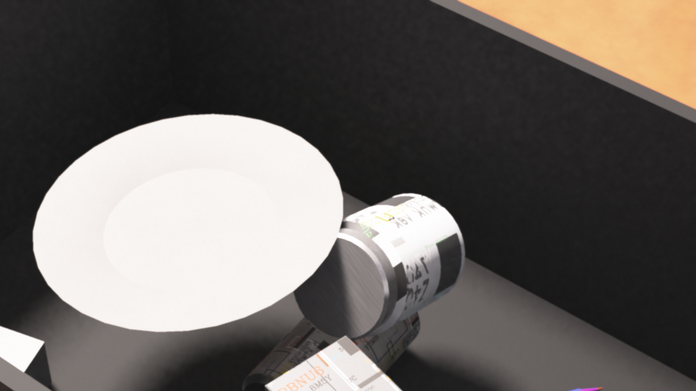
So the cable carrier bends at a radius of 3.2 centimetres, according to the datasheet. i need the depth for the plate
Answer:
87.6 centimetres.
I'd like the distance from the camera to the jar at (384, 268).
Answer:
83.3 centimetres.
